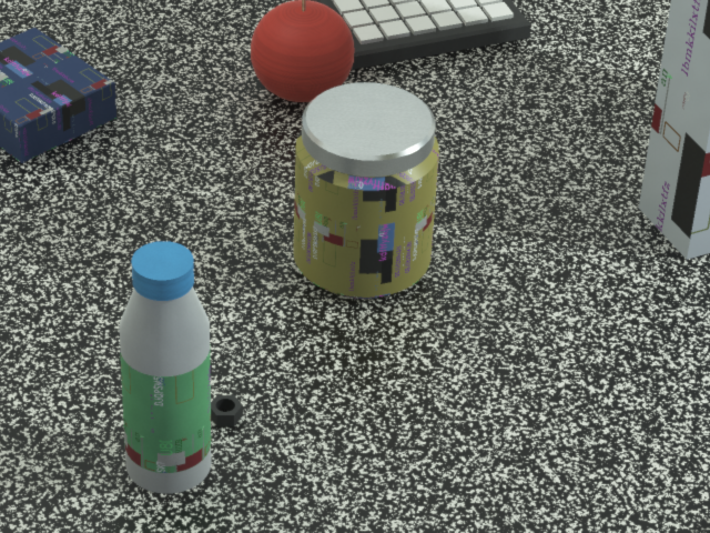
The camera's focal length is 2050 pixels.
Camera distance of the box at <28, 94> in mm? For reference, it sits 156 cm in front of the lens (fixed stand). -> 1560 millimetres
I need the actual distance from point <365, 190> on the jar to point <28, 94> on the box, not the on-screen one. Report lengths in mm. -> roughly 326 millimetres
